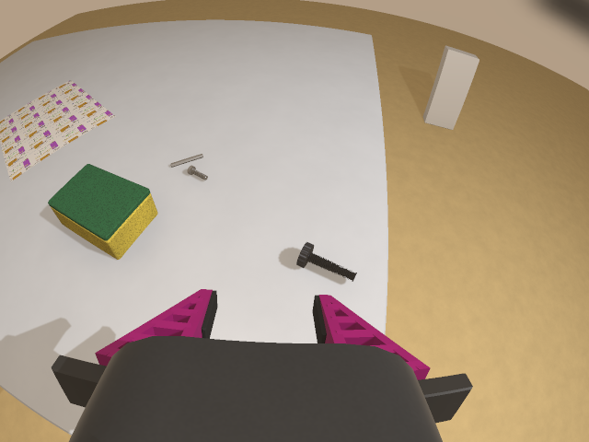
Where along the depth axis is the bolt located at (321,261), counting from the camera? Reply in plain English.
In camera coordinates, the bolt located at (321,261) has a depth of 0.29 m.
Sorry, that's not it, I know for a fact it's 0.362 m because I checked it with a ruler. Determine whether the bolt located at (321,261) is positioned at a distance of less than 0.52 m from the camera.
Yes
